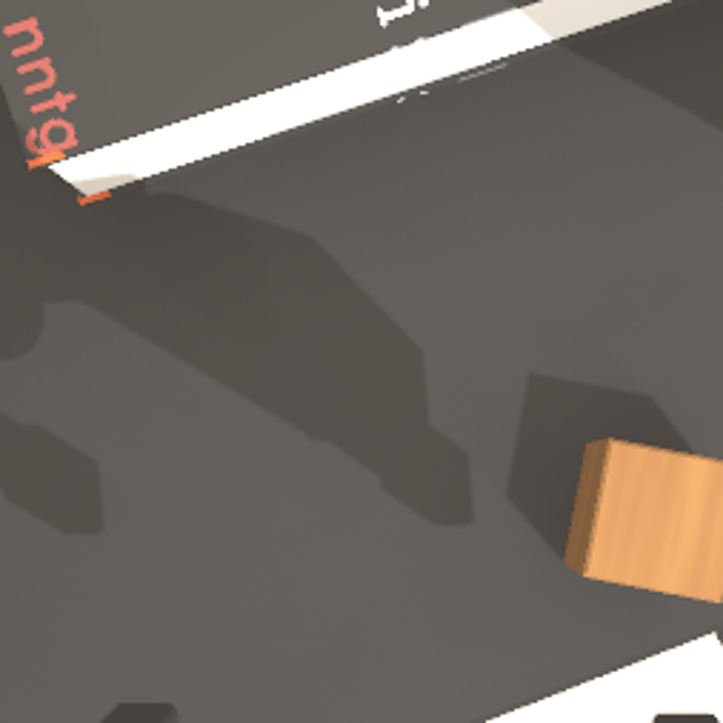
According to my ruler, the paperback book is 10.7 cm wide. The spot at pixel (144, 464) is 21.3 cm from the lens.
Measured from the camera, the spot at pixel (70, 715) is 20.6 cm away.
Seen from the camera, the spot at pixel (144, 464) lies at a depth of 21.3 cm.
